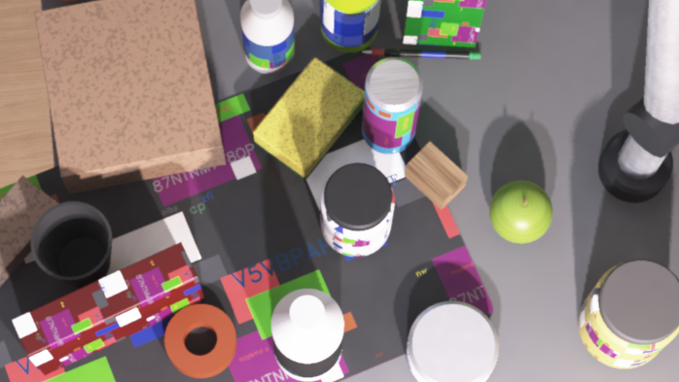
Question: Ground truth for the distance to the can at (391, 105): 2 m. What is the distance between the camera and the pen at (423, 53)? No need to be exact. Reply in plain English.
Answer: 2.2 m from the camera.

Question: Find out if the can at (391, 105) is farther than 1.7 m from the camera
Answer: yes

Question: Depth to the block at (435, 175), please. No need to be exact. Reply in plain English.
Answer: The depth is 2.1 m.

